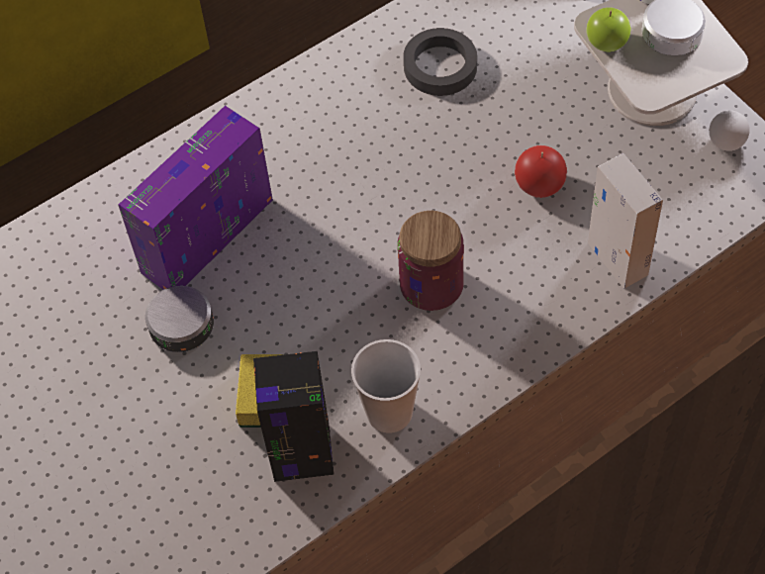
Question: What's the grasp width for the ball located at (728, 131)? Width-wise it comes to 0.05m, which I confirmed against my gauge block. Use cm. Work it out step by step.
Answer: Actual size = 5.0 cm (given)
So the width is 5.0 cm.
